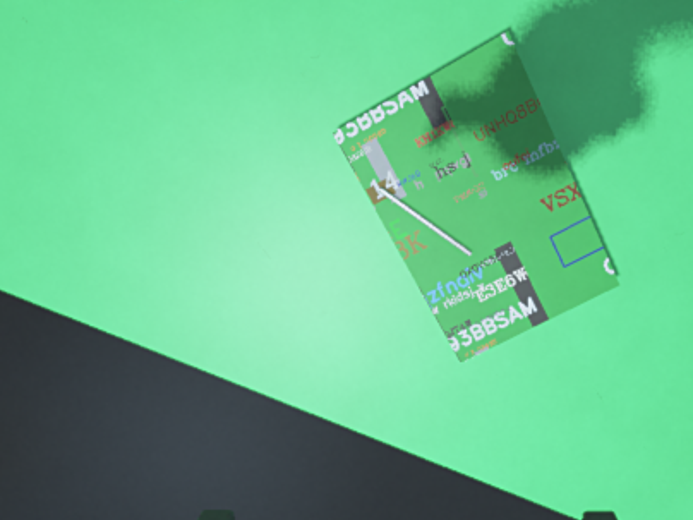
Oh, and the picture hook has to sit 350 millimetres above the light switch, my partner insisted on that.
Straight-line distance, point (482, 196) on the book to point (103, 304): 313 millimetres.
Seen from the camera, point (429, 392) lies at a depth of 477 millimetres.
